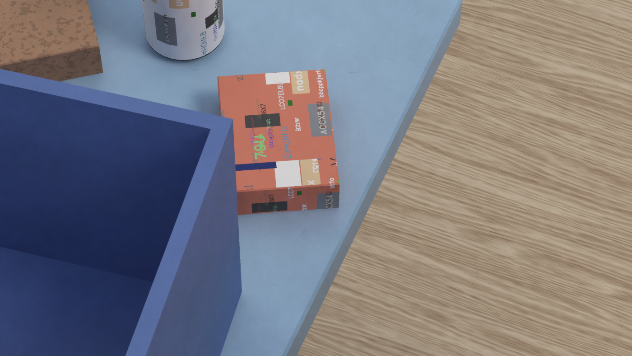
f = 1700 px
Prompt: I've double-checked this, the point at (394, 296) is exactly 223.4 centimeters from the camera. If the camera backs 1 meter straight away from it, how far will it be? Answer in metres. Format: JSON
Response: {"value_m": 3.234}

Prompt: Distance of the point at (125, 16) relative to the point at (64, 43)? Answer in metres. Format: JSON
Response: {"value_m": 0.077}

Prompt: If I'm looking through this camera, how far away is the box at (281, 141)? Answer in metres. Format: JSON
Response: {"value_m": 1.237}

